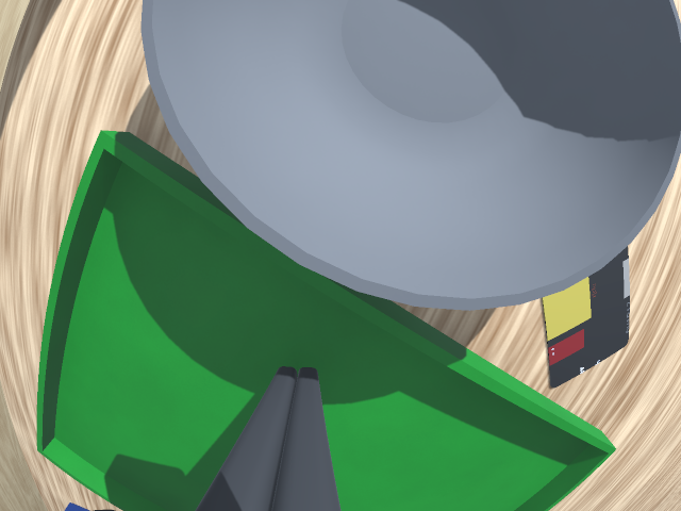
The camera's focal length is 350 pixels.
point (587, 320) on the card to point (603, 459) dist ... 10.1 cm.
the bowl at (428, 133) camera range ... 10.7 cm.
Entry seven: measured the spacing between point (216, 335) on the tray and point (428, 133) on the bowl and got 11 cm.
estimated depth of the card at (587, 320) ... 13.4 cm.
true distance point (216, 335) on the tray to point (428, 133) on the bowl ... 11 cm.
